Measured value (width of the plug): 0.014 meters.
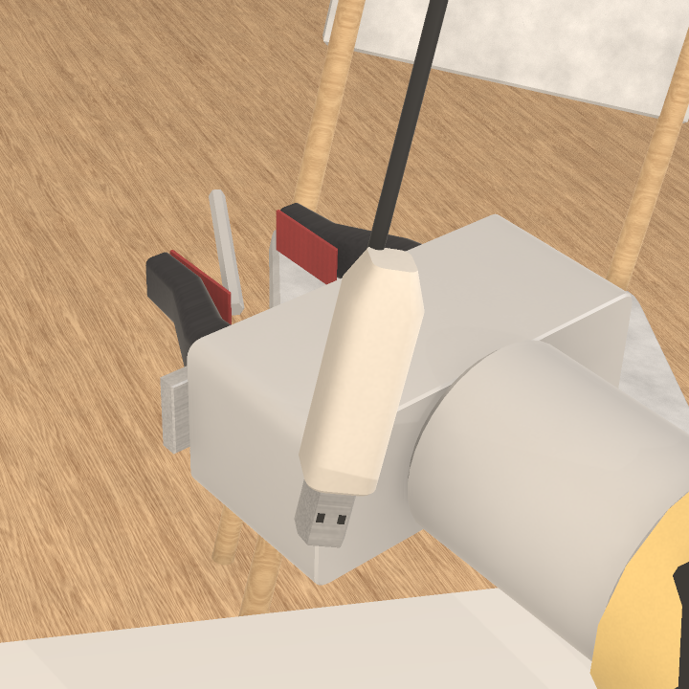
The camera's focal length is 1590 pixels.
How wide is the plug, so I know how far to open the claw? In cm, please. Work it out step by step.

Real size = 1.4 cm, as given
There's nothing to calculate: the width is 1.4 cm.
